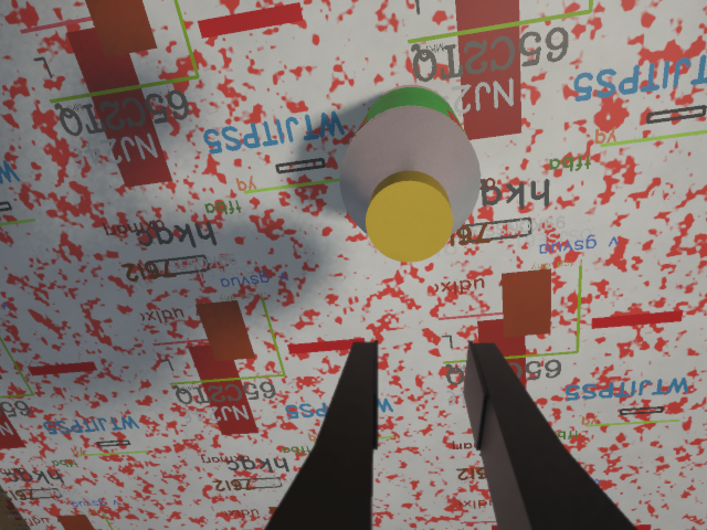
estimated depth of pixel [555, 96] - 11 in
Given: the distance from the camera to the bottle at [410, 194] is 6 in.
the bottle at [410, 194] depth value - 6 in
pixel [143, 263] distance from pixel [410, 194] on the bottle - 10 in
